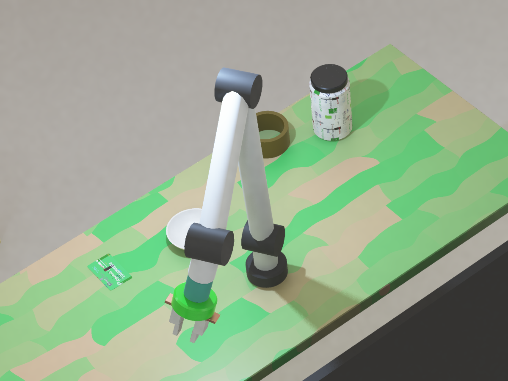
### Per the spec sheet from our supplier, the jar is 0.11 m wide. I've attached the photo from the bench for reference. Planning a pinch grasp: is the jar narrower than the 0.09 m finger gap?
Nope.

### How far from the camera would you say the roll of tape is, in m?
~5.76 m.

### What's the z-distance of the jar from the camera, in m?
~5.62 m.

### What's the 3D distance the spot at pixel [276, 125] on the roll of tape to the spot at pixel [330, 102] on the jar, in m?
~0.21 m.

